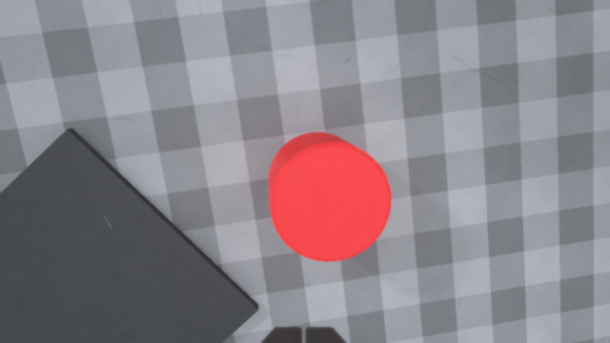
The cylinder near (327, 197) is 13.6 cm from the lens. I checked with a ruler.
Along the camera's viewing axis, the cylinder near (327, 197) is 13.6 cm out.
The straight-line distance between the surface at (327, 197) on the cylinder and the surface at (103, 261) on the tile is 9.4 cm.
